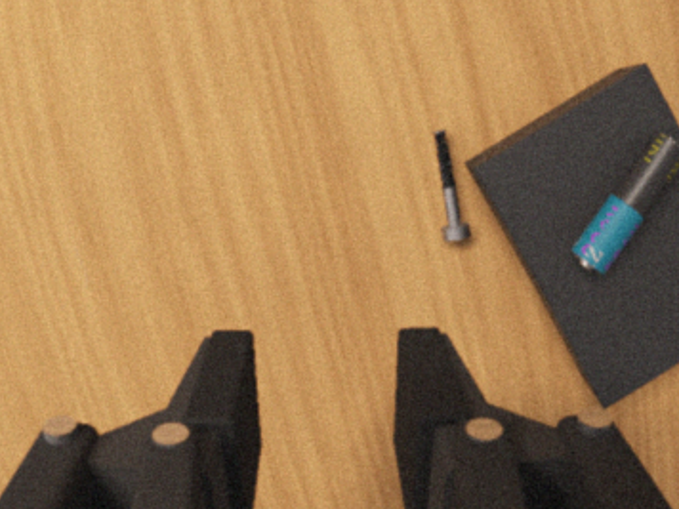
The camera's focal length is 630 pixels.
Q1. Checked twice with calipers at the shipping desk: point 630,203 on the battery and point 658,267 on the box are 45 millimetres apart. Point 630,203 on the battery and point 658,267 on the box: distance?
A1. Straight line: 45 millimetres.

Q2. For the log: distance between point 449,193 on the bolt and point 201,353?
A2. It comes to 199 millimetres.

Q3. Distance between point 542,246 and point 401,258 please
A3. 79 millimetres

